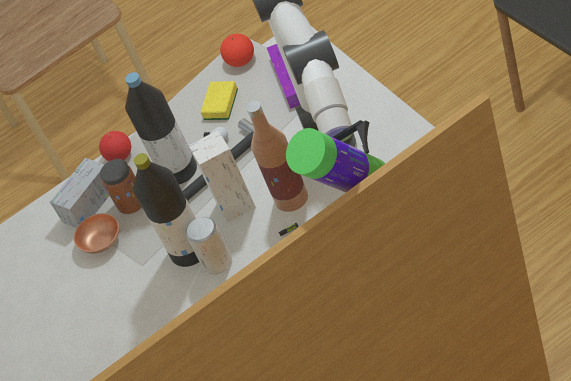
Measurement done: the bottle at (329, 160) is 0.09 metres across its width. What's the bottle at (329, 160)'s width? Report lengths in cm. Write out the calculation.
True span ≈ 9.0 cm, as given
There's nothing to calculate: the width is 9.0 cm.
